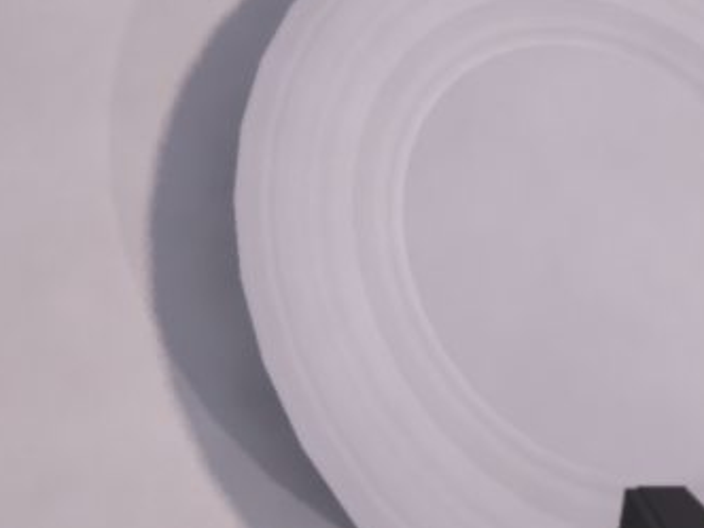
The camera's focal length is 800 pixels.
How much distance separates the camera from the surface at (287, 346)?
about 21.5 cm
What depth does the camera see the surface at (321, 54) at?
about 24.7 cm
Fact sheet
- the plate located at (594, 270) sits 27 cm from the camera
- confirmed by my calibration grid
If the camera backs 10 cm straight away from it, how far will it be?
37 cm
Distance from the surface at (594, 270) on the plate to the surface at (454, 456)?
about 8.3 cm
